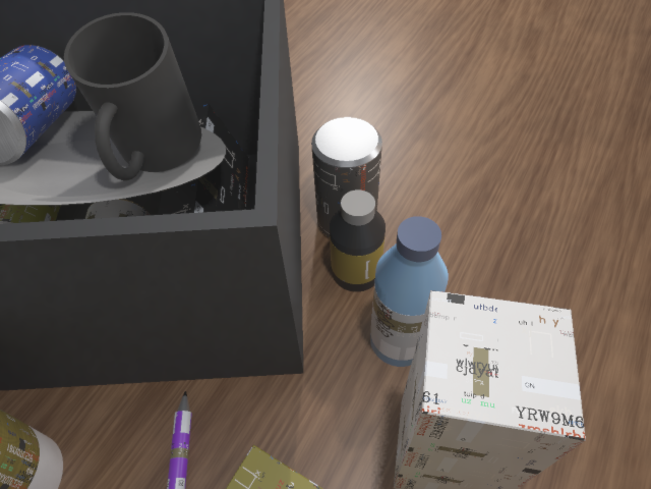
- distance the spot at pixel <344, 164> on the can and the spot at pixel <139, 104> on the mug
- ~0.176 m.
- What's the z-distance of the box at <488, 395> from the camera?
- ~0.252 m.
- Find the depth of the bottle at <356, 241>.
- ~0.448 m.
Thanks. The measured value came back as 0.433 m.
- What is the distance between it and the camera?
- 0.433 m.
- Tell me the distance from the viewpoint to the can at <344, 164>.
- ~0.436 m.
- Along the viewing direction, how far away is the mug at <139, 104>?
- ~0.357 m.
